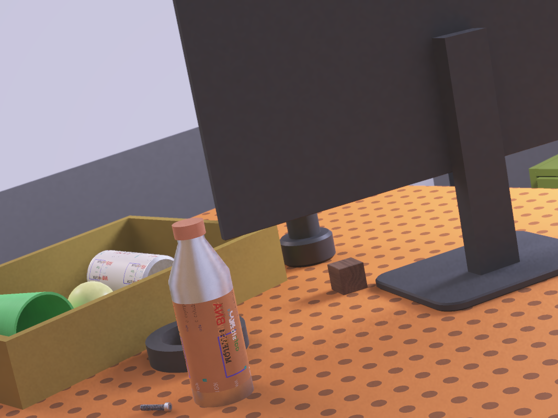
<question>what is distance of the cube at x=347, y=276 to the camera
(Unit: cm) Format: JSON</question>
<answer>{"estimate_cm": 131.8}</answer>
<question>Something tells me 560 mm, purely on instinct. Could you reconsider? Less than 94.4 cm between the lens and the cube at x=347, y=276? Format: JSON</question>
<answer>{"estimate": false}</answer>
